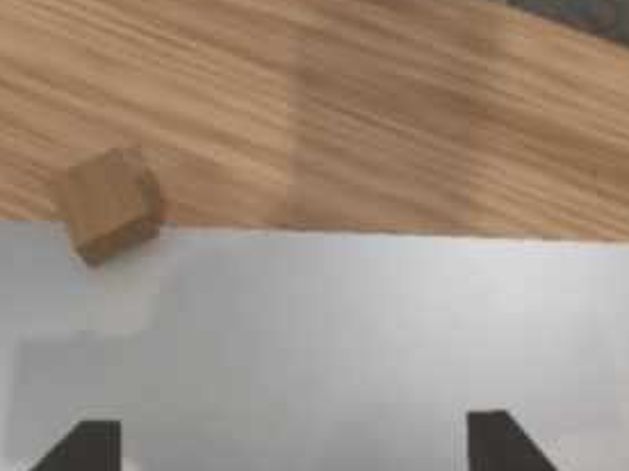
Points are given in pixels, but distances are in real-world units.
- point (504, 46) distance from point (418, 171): 4.9 cm.
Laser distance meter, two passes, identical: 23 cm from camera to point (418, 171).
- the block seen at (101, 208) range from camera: 20.2 cm.
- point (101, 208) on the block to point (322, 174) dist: 6.1 cm.
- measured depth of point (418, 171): 23 cm.
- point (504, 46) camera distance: 24.3 cm.
